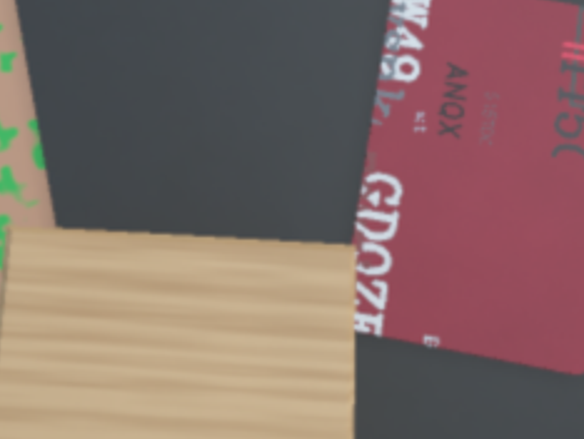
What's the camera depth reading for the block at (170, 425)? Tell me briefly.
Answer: Maybe 6.2 inches.
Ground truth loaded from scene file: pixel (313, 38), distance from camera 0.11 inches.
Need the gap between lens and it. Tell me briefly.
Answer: 0.11 inches can't be right. It looks like about 9.4 inches.
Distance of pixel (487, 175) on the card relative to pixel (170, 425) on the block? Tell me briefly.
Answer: My estimate is 4.2 inches.
